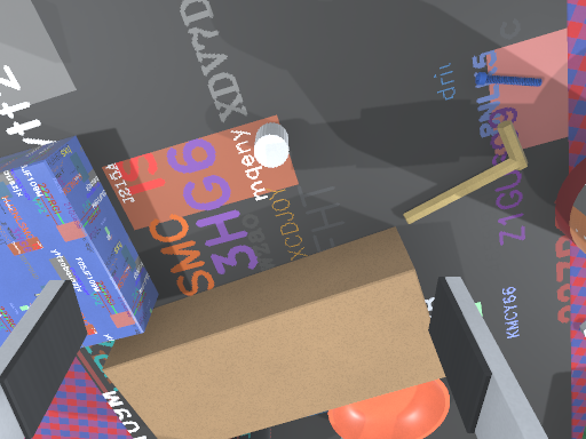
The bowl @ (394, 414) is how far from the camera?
approx. 332mm
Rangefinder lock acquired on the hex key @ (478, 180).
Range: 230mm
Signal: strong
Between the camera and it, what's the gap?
230mm
